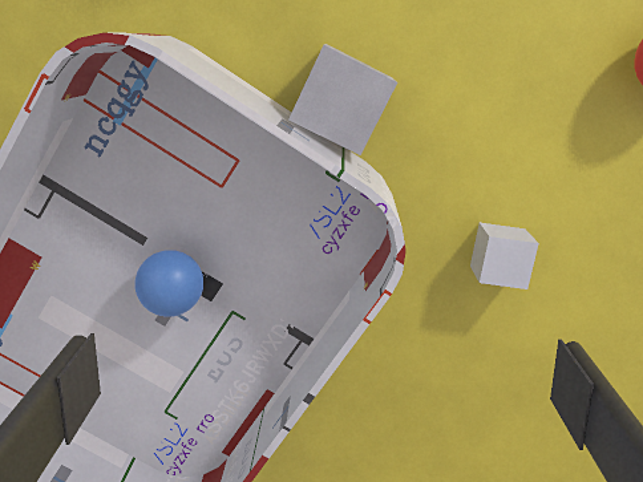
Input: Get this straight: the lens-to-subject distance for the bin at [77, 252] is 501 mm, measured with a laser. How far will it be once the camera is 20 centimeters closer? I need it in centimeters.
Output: 30.1 centimeters
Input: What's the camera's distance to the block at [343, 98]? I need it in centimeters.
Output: Roughly 40.9 centimeters
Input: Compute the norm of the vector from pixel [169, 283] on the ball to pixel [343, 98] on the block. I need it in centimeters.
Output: Roughly 17.8 centimeters
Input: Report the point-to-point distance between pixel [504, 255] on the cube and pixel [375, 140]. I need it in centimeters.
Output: Roughly 12.6 centimeters
